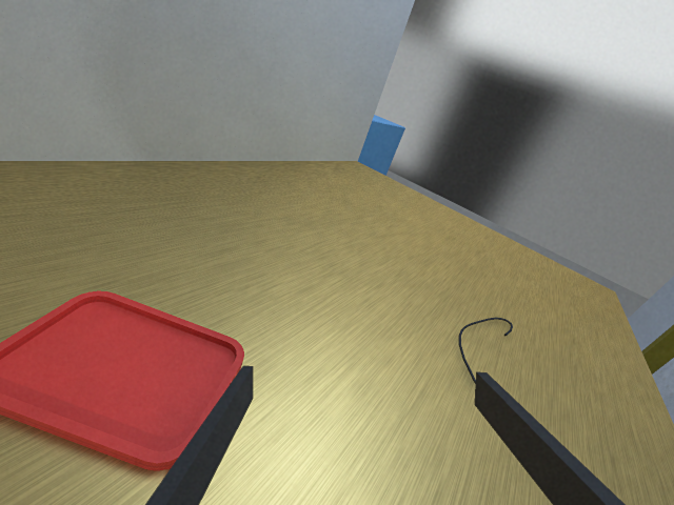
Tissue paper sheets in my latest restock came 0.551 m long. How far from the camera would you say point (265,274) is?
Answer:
Point (265,274) is at a depth of 0.452 m.
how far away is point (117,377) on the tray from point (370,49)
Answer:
As the crow flies, point (117,377) on the tray to point (370,49) is 1.133 m.
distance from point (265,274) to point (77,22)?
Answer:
A straight line from point (265,274) to point (77,22) would be 0.486 m long.
